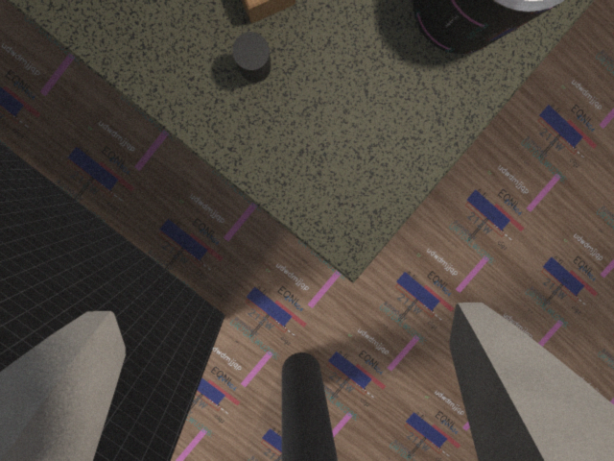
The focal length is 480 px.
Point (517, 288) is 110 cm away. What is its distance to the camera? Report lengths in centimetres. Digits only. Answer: 110
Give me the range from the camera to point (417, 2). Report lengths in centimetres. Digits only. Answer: 34.1
